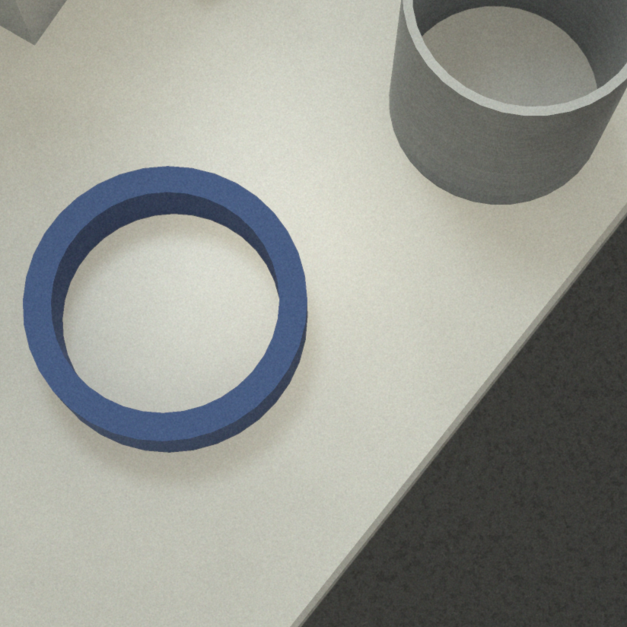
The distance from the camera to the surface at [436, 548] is 117.8 cm.
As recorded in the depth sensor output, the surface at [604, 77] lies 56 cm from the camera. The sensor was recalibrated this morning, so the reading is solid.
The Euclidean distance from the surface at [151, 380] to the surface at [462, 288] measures 12.2 cm.
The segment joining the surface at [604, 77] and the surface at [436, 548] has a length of 77.4 cm.
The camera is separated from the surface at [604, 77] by 56 cm.
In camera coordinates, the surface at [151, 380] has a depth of 55 cm.
